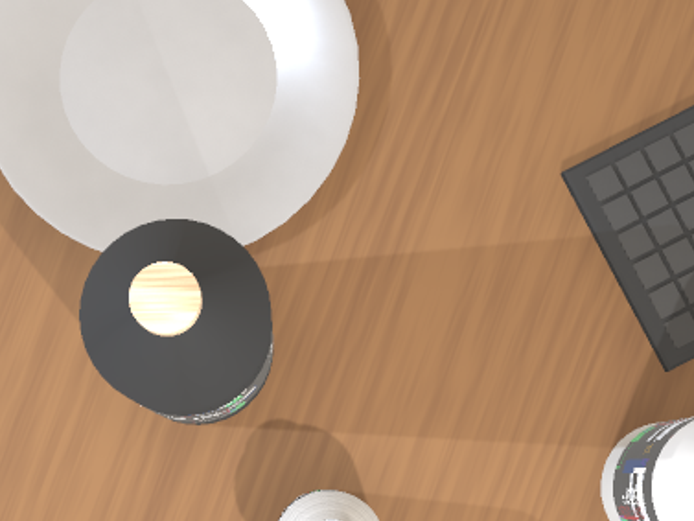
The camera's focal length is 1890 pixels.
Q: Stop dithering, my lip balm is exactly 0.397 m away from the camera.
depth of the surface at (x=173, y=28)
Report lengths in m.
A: 1.111
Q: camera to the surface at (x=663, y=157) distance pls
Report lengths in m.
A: 1.099
